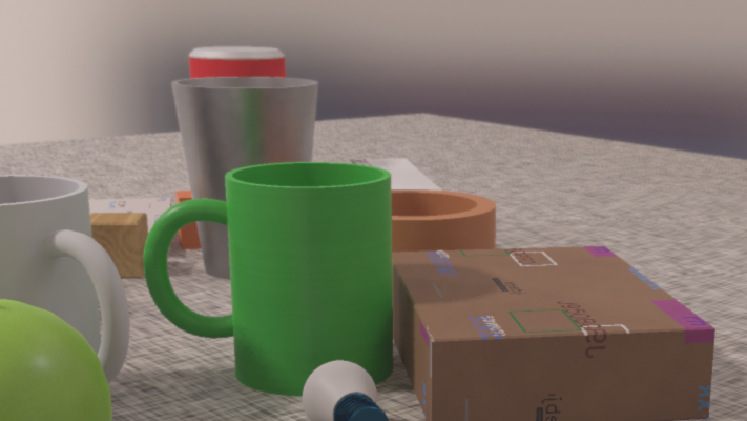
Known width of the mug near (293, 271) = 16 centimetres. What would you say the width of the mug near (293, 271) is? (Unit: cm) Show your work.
Actual size = 16.0 cm (your figure)
So the width is 16.0 cm.
